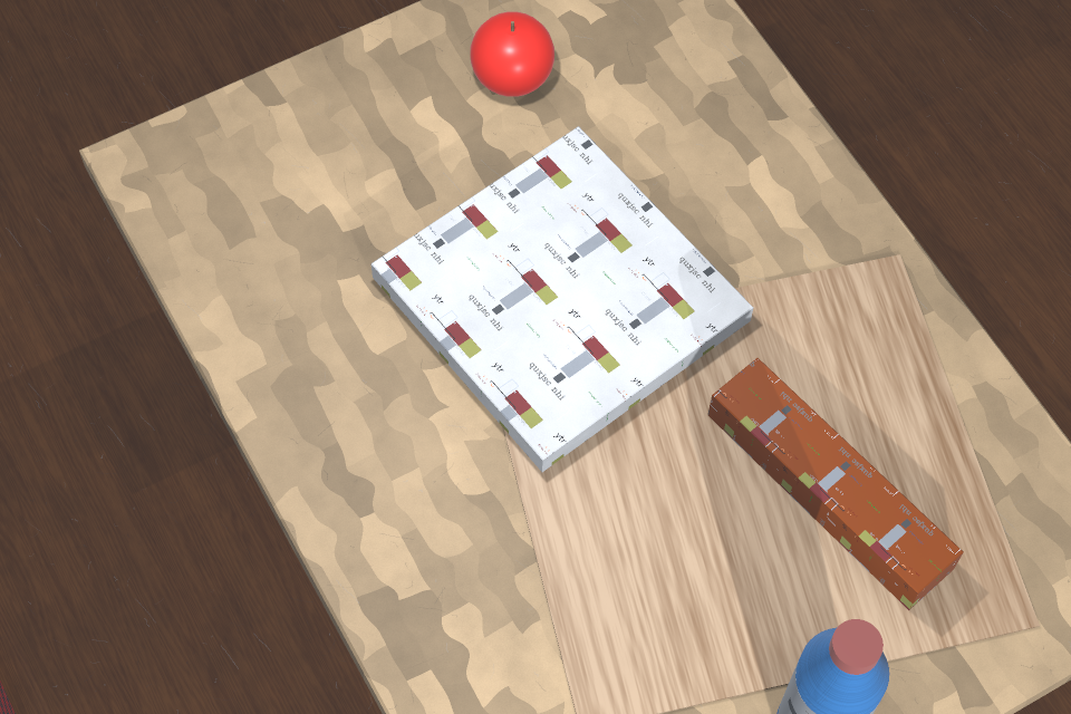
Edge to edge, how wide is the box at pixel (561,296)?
200mm
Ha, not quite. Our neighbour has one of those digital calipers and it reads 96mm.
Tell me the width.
96mm
